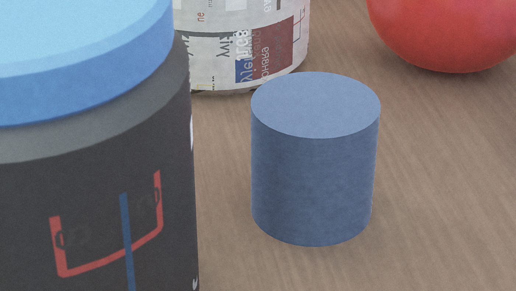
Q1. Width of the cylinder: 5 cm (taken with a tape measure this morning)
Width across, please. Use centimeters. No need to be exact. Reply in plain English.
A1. Width-wise, the cylinder comes in at 5 cm.

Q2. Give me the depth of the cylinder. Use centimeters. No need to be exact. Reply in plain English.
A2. The cylinder is at a depth of 35 cm.

